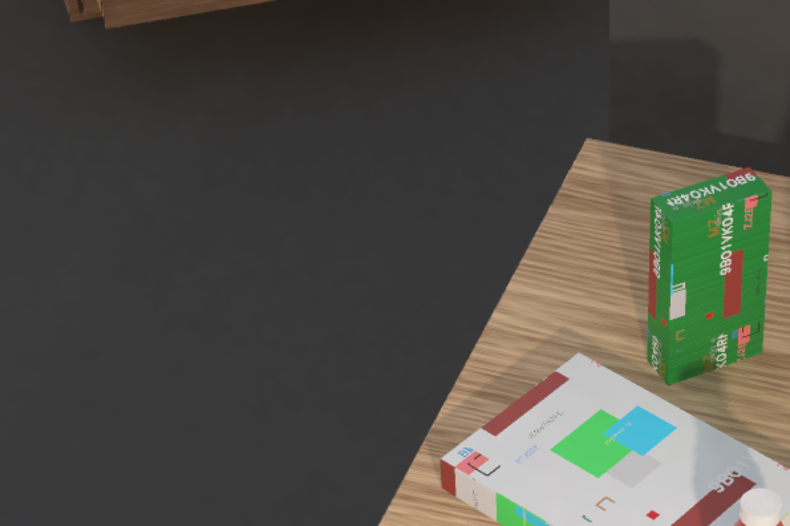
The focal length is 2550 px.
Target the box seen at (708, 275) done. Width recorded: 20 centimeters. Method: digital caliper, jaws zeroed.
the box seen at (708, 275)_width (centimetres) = 20
